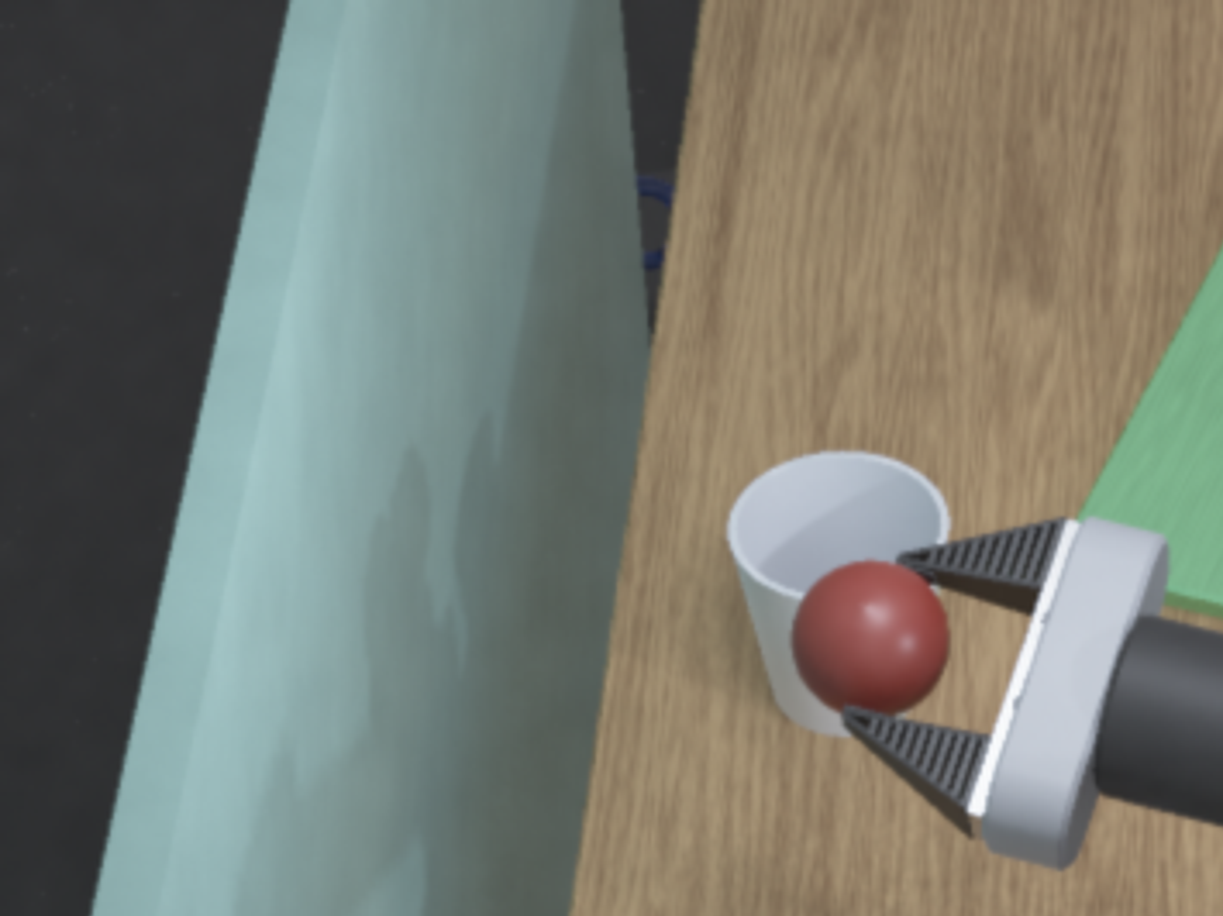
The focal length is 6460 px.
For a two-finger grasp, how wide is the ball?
About 0.06 m
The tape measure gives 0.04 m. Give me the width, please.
0.04 m
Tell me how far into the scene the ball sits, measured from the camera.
About 1.62 m
